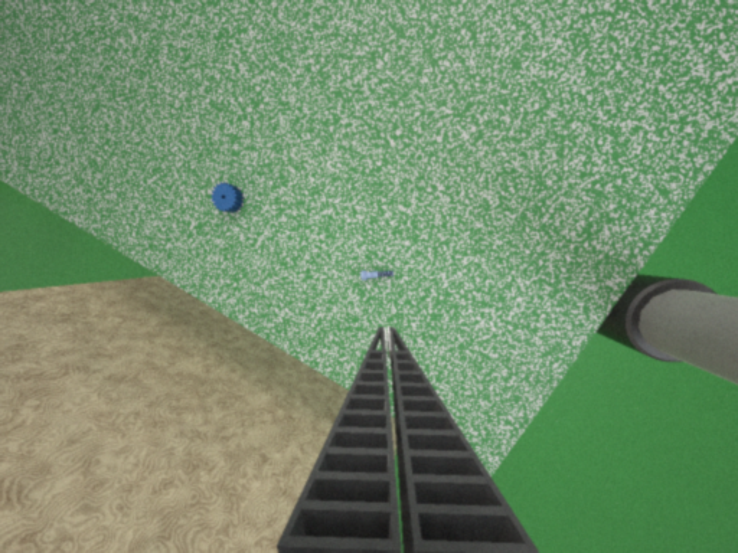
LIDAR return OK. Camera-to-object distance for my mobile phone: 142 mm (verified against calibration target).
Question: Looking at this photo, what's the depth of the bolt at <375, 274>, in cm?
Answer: 33.2

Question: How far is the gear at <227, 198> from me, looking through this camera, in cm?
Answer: 34.9

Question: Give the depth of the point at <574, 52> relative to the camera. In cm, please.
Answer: 28.1

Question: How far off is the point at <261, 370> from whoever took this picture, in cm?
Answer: 83.3

